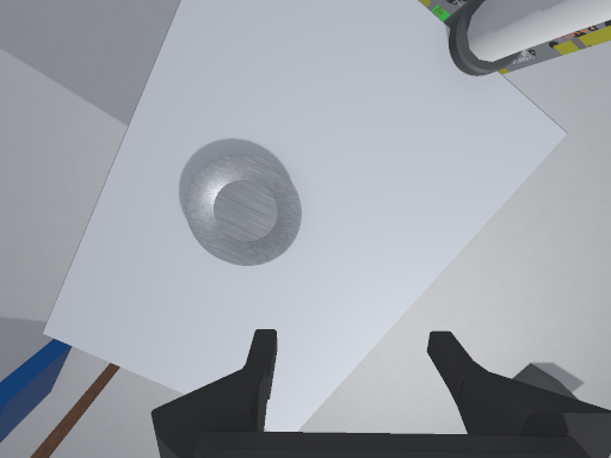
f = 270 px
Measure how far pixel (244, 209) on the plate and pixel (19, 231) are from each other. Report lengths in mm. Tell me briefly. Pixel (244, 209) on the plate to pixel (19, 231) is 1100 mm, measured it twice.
Measured point to point, pixel (244, 209) on the plate and pixel (19, 231) are 1100 mm apart.
